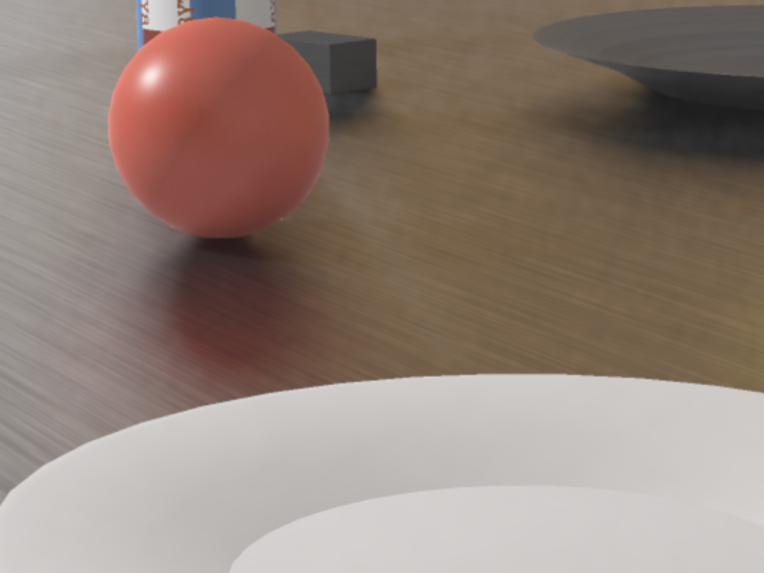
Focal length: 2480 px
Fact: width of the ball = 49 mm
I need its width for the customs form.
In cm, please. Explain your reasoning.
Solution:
Physical span ≈ 4.9 cm (your figure)
There's nothing to calculate: the width is 4.9 cm.
